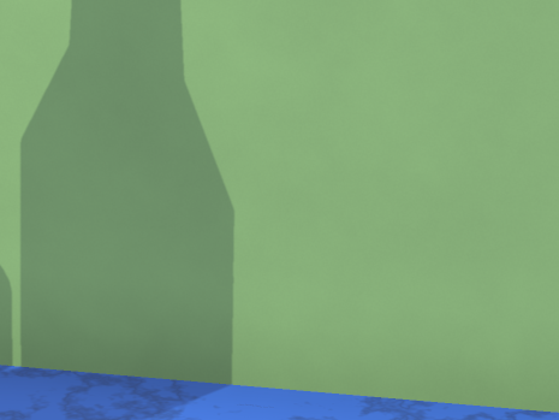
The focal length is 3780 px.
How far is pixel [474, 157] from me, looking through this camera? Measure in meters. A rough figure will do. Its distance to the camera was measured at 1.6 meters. Depth: 1.6 meters.
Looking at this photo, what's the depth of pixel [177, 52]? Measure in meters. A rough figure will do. It's 1.6 meters away.
